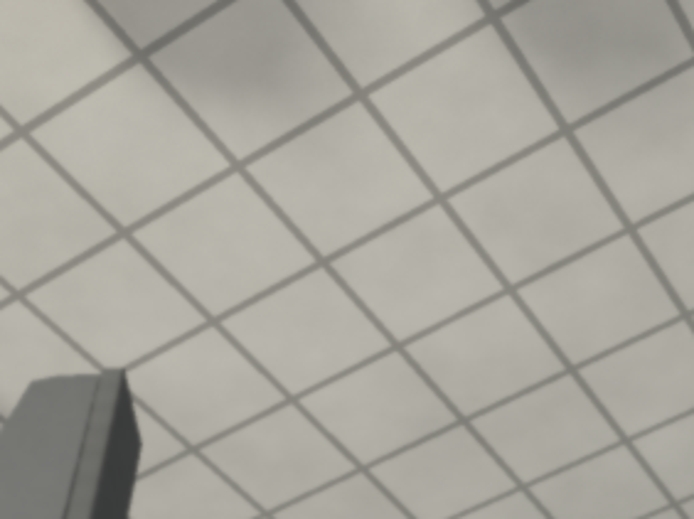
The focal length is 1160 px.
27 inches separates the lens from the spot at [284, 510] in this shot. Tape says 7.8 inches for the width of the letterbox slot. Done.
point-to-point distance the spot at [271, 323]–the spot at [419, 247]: 3.5 inches
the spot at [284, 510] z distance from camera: 27 inches
